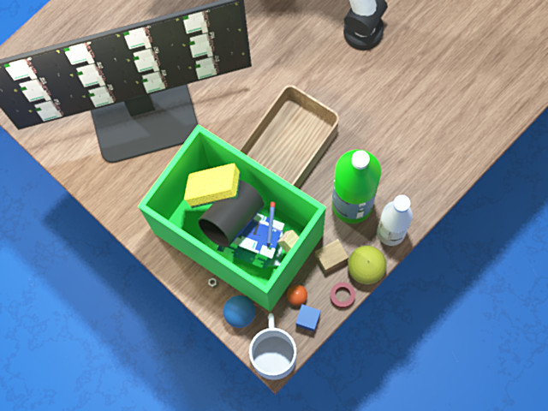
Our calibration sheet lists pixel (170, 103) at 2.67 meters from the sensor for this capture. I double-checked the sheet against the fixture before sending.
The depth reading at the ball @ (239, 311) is 2.45 meters.
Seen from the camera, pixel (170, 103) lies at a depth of 2.67 meters.
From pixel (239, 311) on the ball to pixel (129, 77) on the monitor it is 0.63 meters.
